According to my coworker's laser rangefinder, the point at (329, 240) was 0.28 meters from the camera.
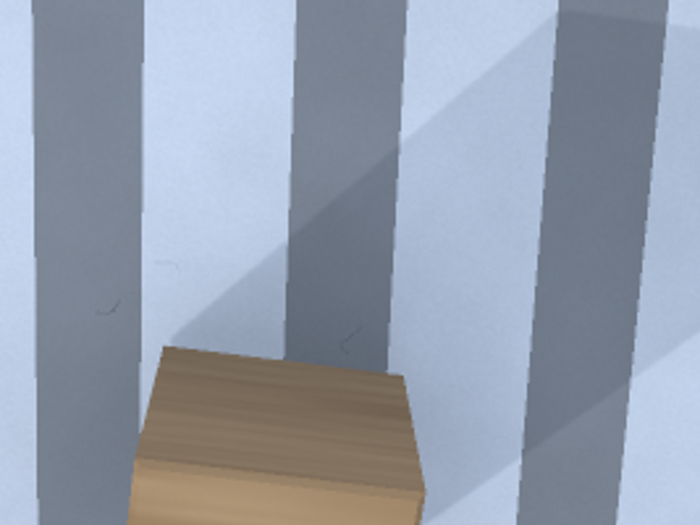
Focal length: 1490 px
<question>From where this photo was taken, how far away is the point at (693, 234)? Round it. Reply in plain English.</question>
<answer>The depth is 0.28 meters.</answer>
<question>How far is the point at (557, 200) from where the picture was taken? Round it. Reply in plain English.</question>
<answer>The depth is 0.28 meters.</answer>
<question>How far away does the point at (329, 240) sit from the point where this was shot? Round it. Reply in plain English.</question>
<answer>Based on your figure, 0.28 meters.</answer>
